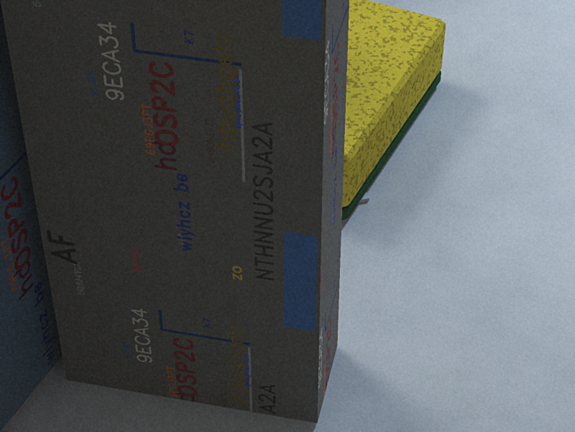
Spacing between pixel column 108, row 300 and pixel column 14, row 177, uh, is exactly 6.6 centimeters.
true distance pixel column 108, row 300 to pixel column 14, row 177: 6.6 centimeters
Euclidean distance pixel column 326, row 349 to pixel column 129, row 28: 17.5 centimeters
